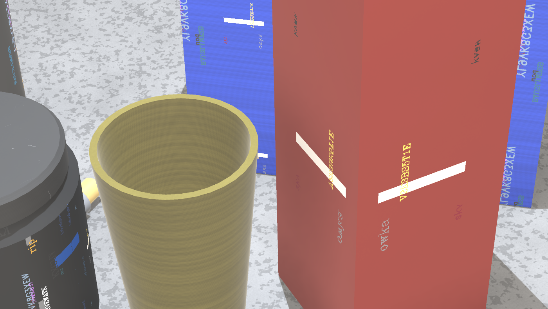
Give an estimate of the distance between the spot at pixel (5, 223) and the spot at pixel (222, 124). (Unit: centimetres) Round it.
10 centimetres
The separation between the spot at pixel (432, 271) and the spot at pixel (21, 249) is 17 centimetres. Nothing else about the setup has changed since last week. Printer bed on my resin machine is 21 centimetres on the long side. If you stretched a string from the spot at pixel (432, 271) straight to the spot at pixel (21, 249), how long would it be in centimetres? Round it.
17 centimetres
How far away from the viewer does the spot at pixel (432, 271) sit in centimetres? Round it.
51 centimetres
